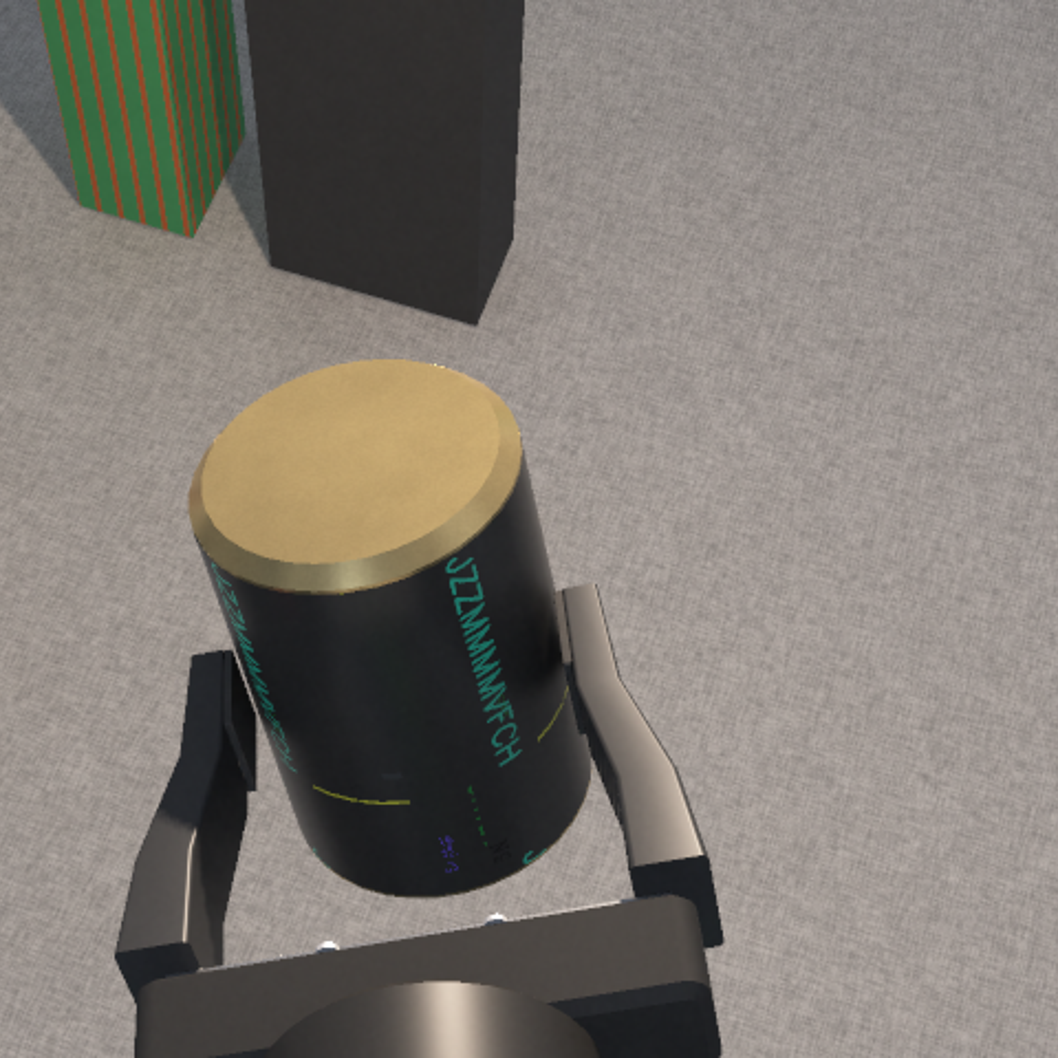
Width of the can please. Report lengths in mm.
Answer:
72 mm
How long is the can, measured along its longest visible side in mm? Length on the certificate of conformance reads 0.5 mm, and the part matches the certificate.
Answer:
Roughly 126 mm. The 0.5 mm figure must have the wrong number or unit.
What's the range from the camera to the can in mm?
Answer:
492 mm
